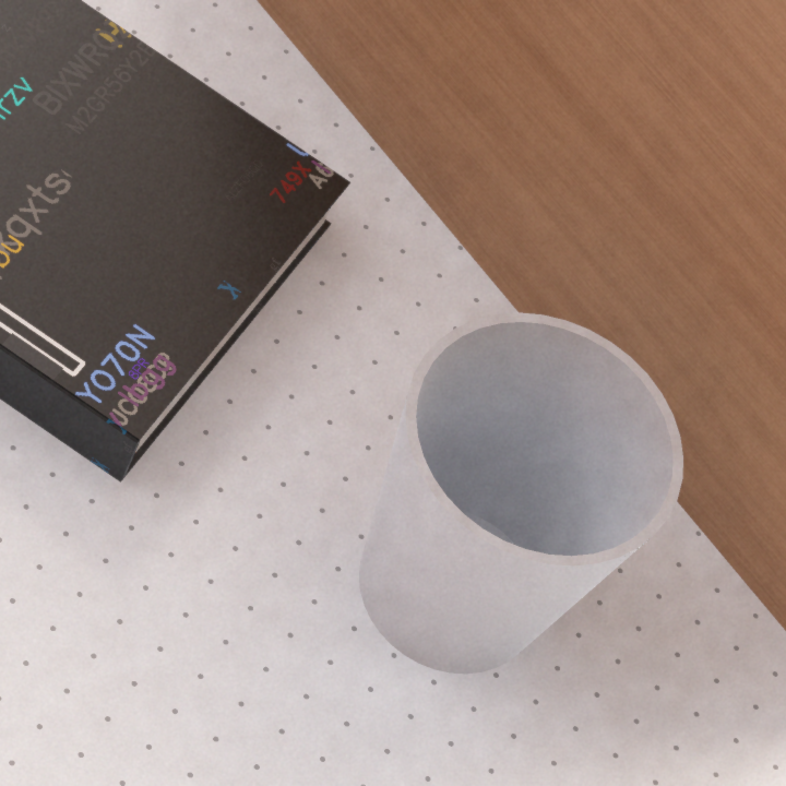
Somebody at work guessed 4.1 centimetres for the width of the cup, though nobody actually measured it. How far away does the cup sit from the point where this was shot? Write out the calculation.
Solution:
Real size ≈ 7.4 cm
Edges: (410, 385), (590, 590)
Size in pixels = √((590 − 410)² + (590 − 385)²) = 273 px
Focal length ≈ 3210 px
Depth = focal length × real size ÷ size in pixels = 3210 × 7.4 ÷ 273 = 87.0 cm
